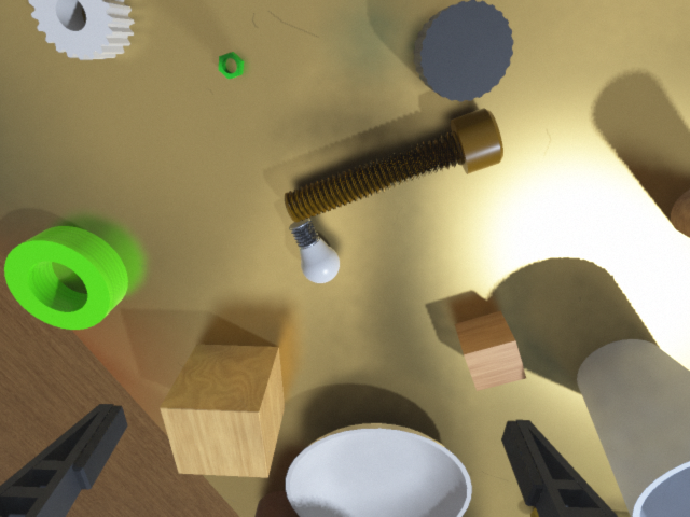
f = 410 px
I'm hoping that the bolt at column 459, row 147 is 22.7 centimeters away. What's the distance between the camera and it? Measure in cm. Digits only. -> 17.6
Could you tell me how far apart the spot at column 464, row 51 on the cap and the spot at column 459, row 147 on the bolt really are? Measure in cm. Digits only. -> 3.8
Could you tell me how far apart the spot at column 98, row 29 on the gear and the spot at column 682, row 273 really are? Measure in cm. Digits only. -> 30
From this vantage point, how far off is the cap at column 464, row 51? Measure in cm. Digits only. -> 15.2
